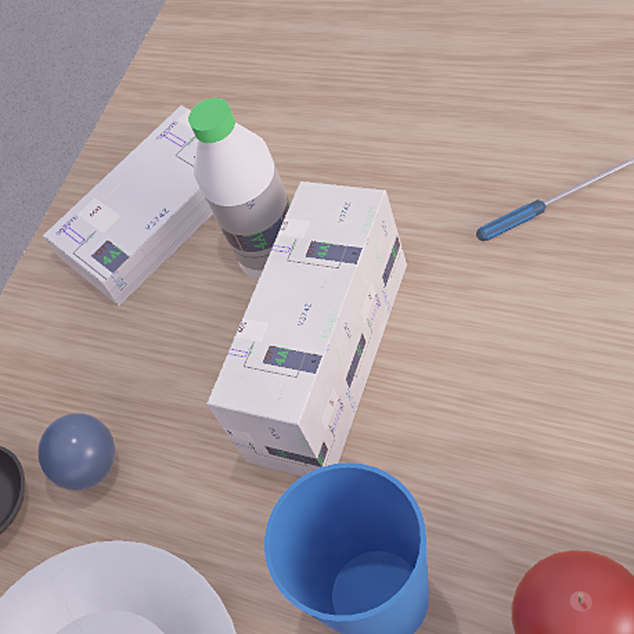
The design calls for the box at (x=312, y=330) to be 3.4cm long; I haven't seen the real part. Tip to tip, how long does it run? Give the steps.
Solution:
Distance from the camera: about 69.1 cm
Opposite edges: (261, 465), (358, 187)
Span in the image = sqrt((358 - 261)^2 + (465 - 187)^2) = 294 px
Focal length: about 990 px
Real span = distance from the camera * span in the image / focal length = 69.1 * 294 / 990 = 20.5 cm
